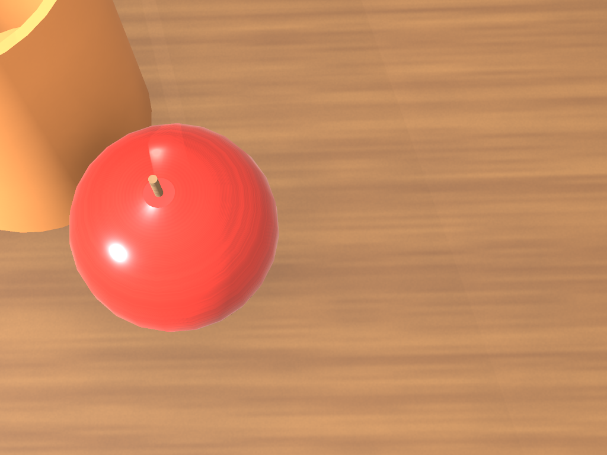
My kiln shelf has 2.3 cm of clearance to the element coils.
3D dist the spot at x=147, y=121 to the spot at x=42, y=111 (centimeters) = 7.6
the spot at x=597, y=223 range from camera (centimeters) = 39
